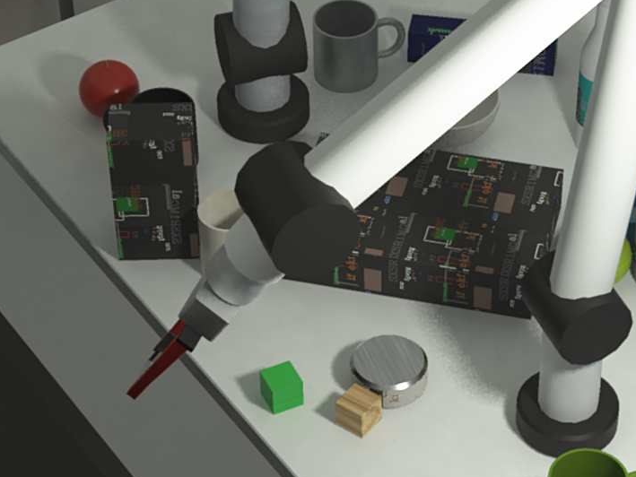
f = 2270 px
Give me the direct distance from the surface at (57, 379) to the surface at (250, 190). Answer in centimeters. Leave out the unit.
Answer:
187
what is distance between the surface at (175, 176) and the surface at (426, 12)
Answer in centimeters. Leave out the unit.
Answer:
57
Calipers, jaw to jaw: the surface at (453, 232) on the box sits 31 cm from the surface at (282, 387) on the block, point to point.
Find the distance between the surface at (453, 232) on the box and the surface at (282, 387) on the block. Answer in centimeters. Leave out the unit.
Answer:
31
